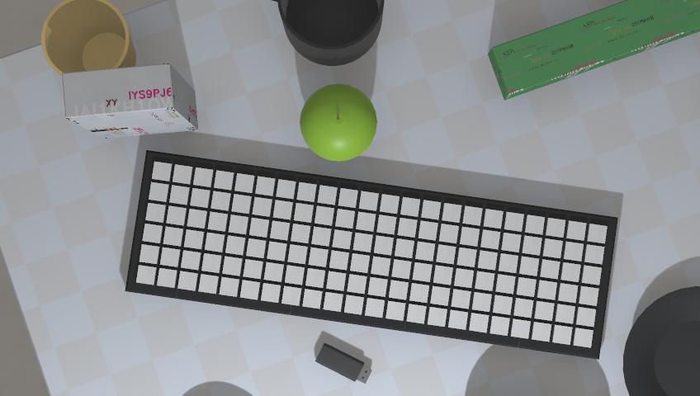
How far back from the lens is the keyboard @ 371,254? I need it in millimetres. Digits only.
1215
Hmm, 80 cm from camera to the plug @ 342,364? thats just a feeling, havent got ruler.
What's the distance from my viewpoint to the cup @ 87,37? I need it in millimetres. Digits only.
1227
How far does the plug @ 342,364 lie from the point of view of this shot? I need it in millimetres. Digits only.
1215
